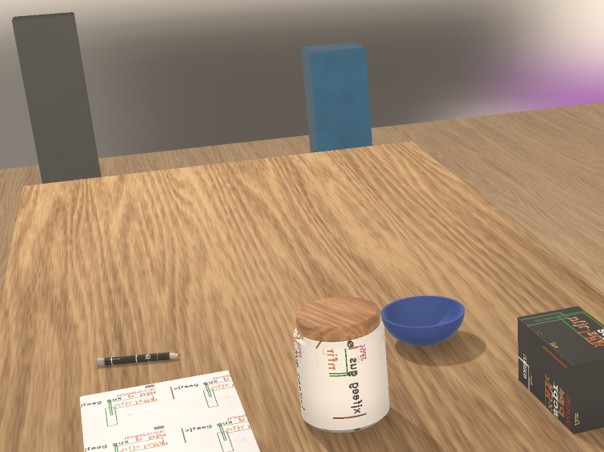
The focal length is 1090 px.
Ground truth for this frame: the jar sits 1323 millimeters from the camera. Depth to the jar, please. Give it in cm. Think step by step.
Depth = 132.3 cm (as stated)
No estimate is needed, so the answer is 132.3 cm.
